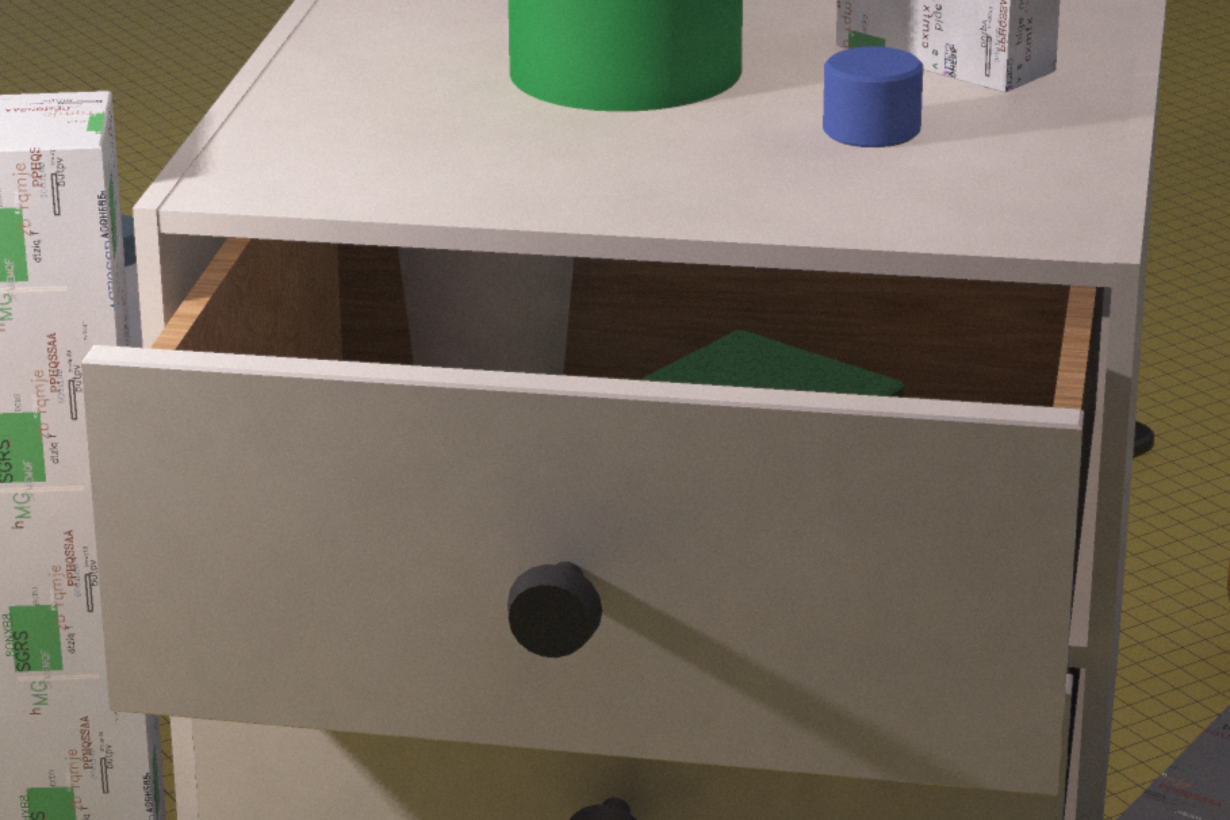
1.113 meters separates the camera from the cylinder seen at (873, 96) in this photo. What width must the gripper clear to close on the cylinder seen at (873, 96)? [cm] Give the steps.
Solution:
Depth = 111.3 cm (from the question)
Endpoints: (824, 96), (922, 96)
Apparent size = 922 − 824 = 98 px
Focal length ≈ 3430 px
Actual size = depth × apparent size ÷ focal length = 111.3 × 98 ÷ 3430 = 3.2 cm
